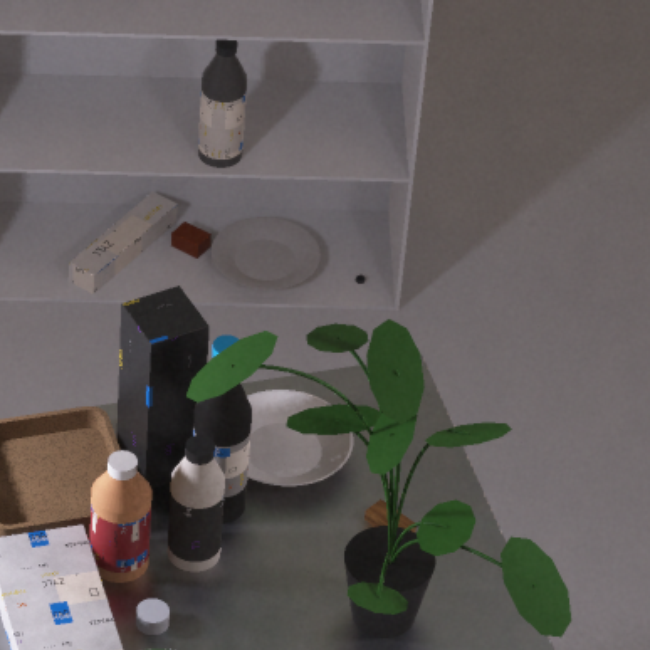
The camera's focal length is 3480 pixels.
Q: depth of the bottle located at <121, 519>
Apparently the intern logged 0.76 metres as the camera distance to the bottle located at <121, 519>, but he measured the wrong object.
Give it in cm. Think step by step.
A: True size ≈ 6.0 cm
Endpoints: (92, 515), (151, 517)
Size in the image = √((151 - 92)² + (517 - 515)²) = 59 px
Depth = focal length × true size / size in the image = 3480 × 6.0 / 59 = 353.9 cm
